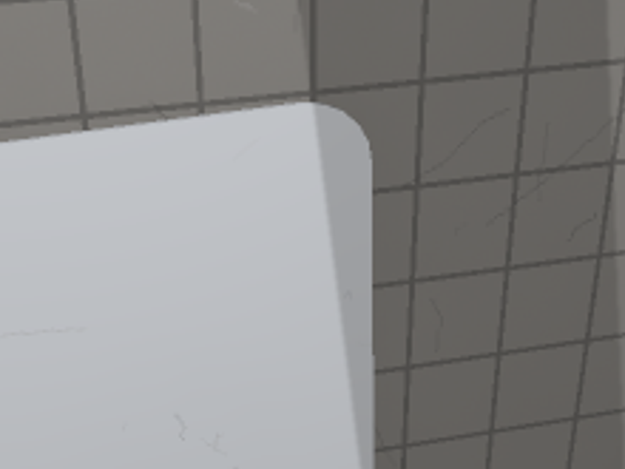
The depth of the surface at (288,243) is 7.1 inches.
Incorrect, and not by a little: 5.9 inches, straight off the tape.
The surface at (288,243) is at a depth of 5.9 inches.
